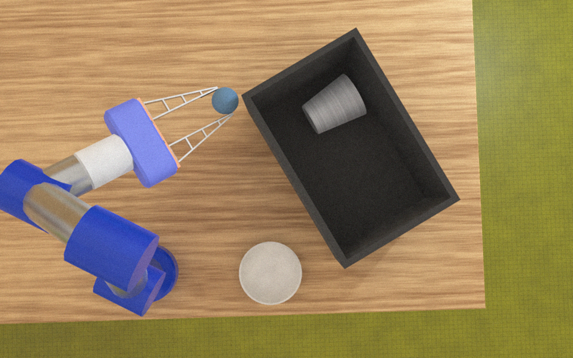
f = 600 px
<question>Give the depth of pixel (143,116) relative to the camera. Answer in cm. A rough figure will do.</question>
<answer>87</answer>
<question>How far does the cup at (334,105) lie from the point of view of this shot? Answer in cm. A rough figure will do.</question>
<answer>98</answer>
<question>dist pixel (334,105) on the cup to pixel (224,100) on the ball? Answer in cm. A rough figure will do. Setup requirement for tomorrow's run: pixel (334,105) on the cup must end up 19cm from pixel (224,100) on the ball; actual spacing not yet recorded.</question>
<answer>18</answer>
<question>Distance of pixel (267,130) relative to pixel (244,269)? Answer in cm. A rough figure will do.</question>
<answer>27</answer>
